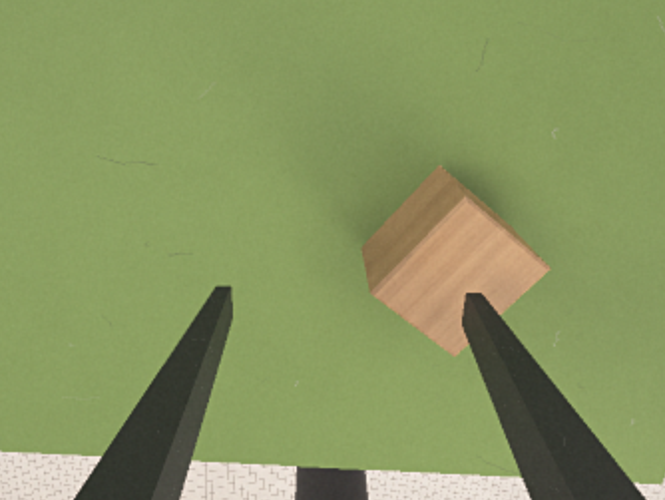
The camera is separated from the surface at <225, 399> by 283 millimeters.
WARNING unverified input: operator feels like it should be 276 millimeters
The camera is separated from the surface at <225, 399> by 283 millimeters.
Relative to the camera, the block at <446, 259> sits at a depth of 196 millimeters.
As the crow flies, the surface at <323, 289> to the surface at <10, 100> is 171 millimeters.
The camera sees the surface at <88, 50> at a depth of 196 millimeters.
